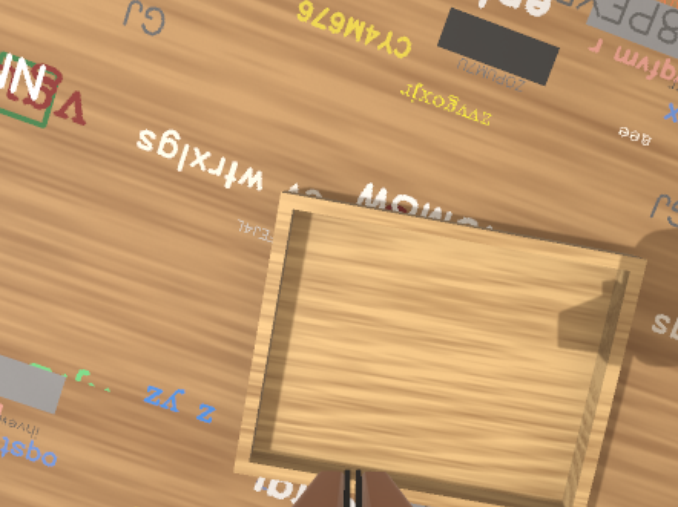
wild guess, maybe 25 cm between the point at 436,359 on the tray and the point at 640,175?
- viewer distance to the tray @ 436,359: 21.9 cm
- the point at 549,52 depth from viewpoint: 20.6 cm
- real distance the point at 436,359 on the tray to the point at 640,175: 9.5 cm
